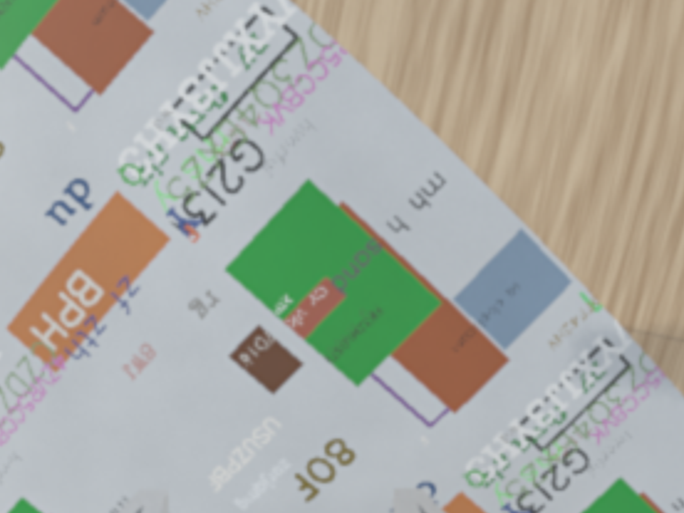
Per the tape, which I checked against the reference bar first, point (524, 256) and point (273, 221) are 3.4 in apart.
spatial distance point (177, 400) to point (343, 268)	3 in
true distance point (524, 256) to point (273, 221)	3.4 in
